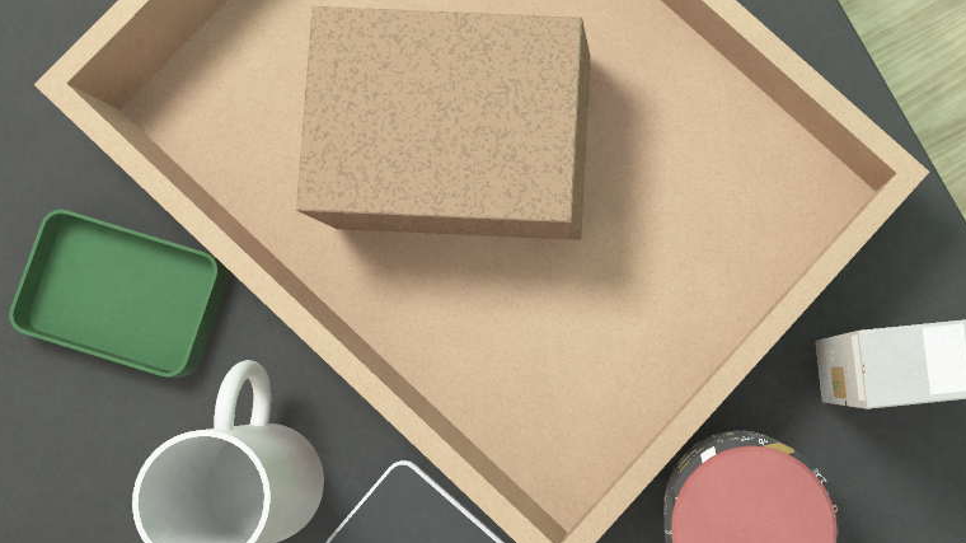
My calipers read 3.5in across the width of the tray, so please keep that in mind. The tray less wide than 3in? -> no
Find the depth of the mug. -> 34.6in from the camera.
